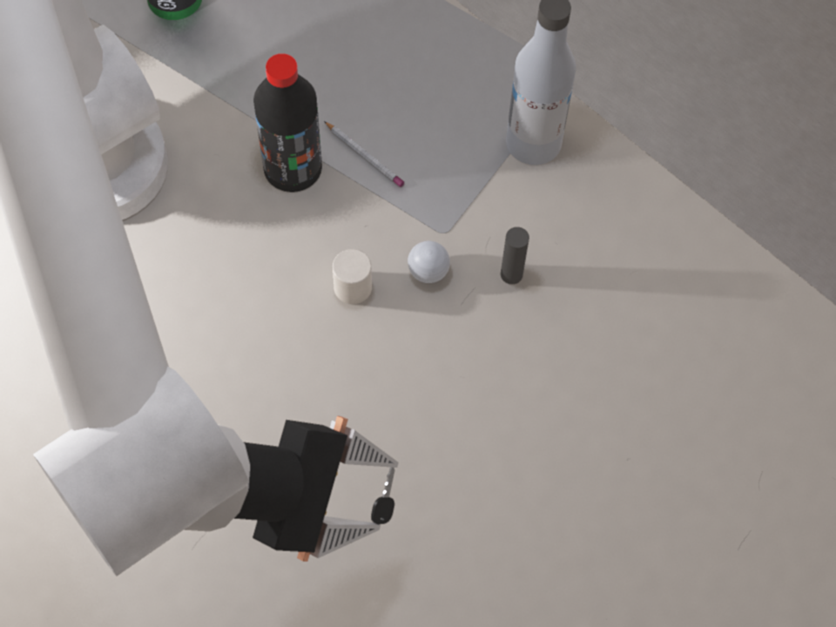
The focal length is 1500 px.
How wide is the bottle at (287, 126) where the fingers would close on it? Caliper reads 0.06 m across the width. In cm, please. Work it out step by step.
Real size = 6.0 cm, as given
Answer: 6.0 cm
